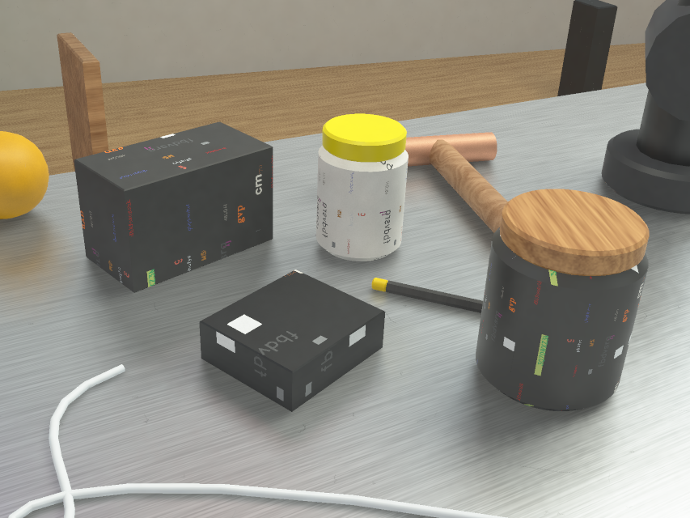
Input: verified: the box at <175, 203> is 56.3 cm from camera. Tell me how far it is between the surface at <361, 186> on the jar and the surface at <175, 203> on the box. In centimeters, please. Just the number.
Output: 12.7
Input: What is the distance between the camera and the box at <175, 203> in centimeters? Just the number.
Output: 56.3
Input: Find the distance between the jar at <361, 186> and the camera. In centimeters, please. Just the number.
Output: 58.3
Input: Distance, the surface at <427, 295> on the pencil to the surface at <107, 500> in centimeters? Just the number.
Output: 25.4
